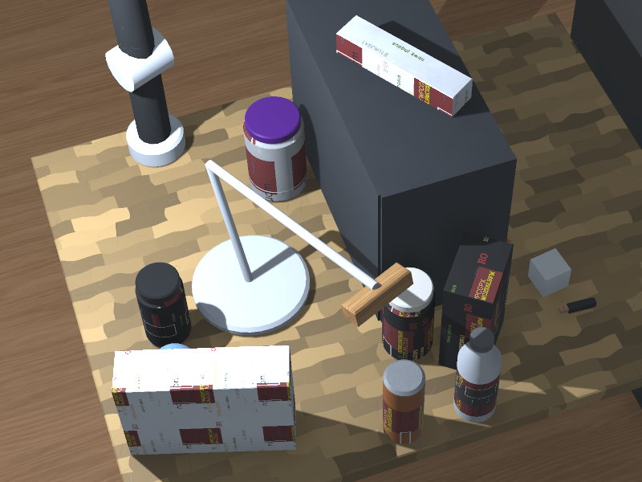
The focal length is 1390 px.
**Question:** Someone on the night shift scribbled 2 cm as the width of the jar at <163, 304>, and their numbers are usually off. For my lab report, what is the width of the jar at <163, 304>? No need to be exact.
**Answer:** 6 cm

